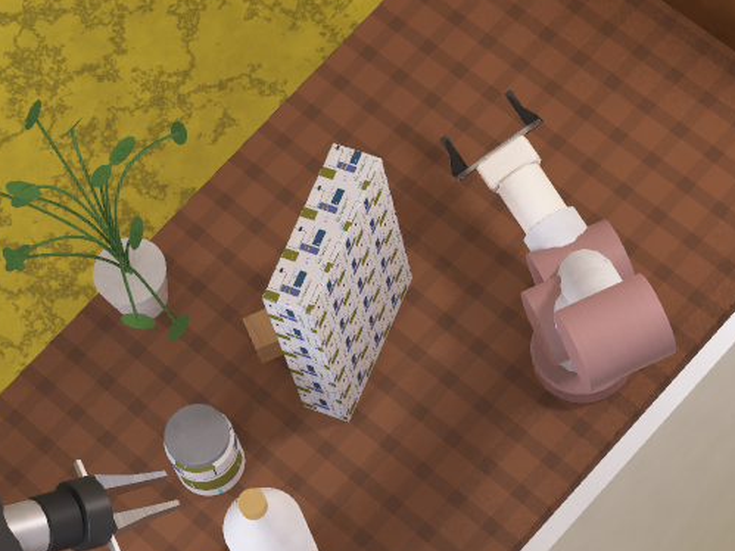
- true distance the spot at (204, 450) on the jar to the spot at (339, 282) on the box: 0.28 m.
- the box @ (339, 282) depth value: 2.99 m.
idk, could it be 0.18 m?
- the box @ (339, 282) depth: 2.99 m.
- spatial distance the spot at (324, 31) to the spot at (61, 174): 0.48 m.
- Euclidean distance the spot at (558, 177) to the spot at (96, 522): 0.75 m.
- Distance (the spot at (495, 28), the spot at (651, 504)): 0.84 m.
